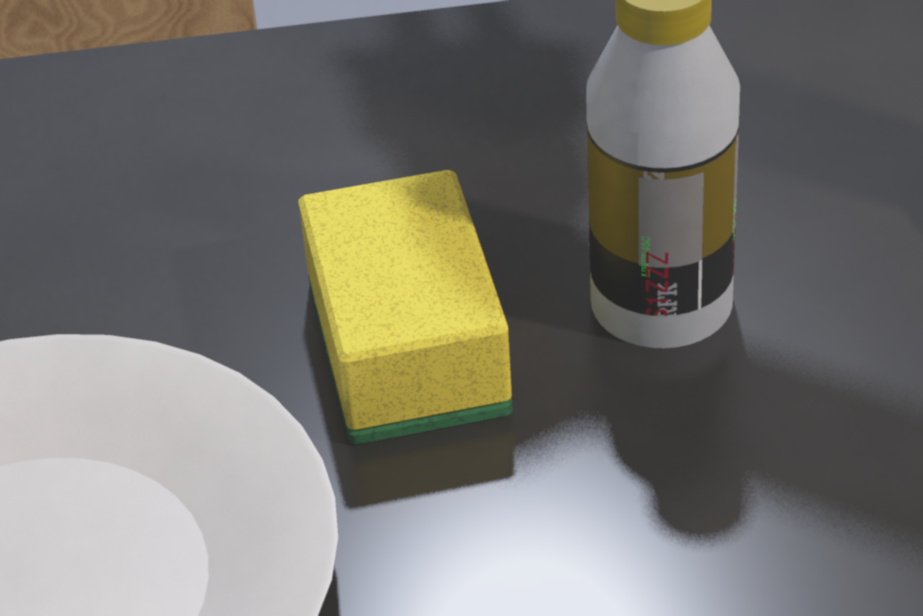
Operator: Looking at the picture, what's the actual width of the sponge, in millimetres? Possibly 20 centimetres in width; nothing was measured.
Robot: 59 millimeters
